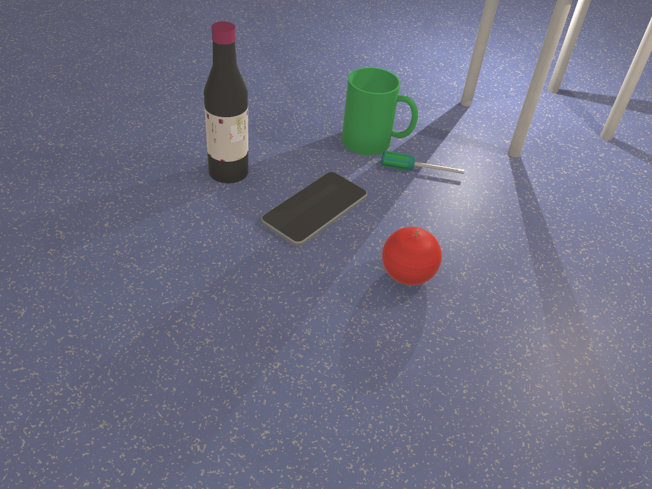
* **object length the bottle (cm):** 23.4
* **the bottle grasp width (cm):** 5.8
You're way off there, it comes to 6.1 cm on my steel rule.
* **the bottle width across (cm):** 6.1
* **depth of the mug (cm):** 104.8
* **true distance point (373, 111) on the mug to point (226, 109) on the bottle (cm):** 24.8
